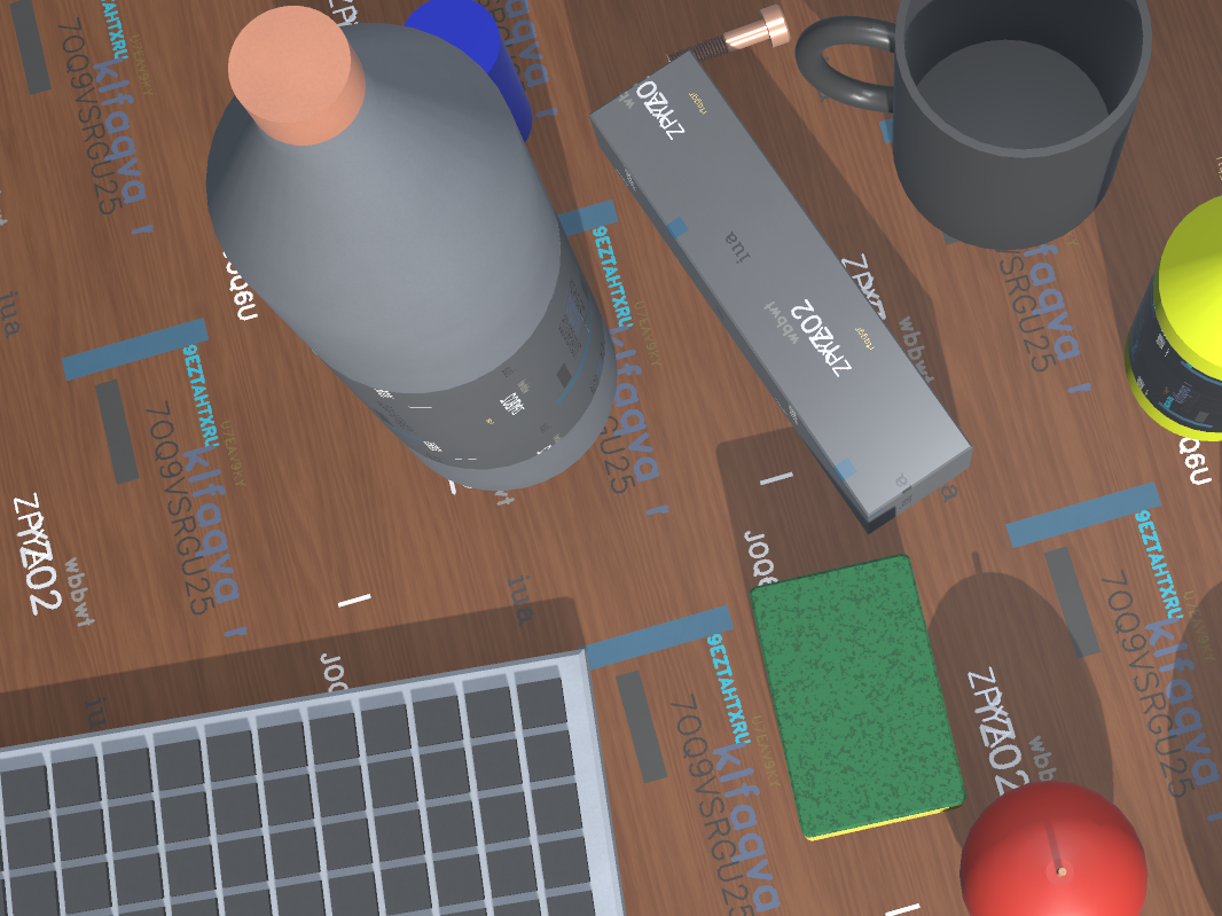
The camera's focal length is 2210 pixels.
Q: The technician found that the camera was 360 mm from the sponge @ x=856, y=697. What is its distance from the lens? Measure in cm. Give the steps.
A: Distance from the camera = 36.0 cm (your figure)
So the depth is 36.0 cm.
